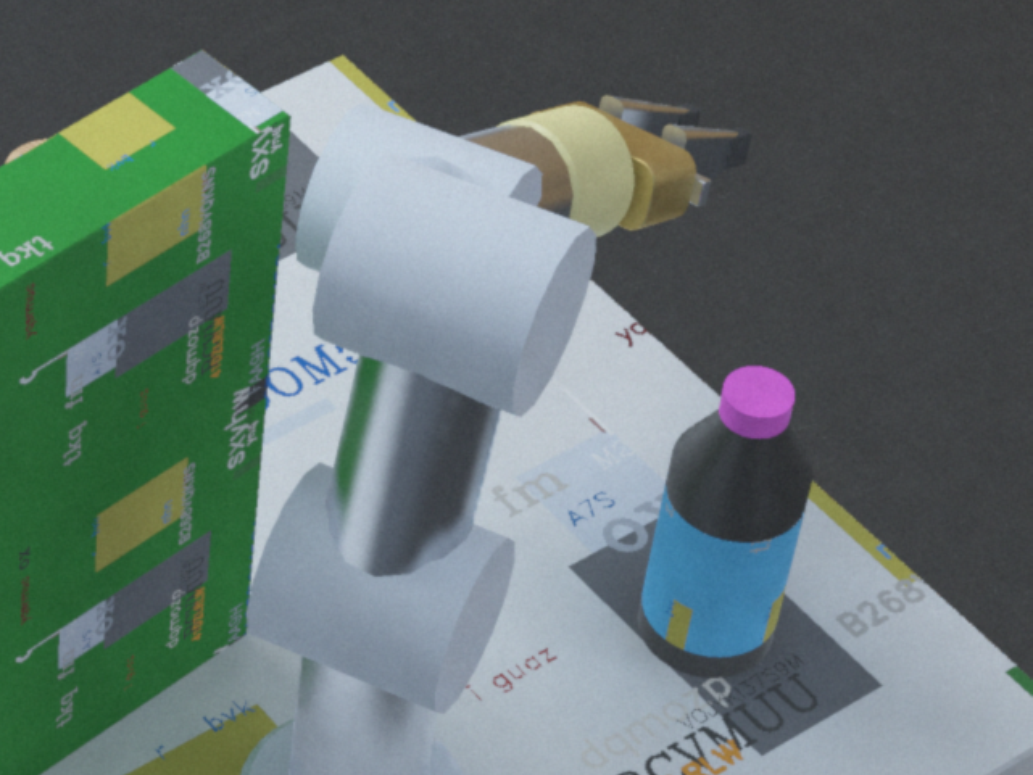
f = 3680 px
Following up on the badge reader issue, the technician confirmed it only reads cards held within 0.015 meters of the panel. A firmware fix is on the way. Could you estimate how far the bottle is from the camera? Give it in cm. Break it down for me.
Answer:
Physical size ≈ 5.9 cm
Edges: (661, 506), (796, 536)
Size in pixels = √((796 − 661)² + (536 − 506)²) = 138 px
Depth = focal length × physical size / size in pixels = 3680 × 5.9 / 138 = 157.3 cm
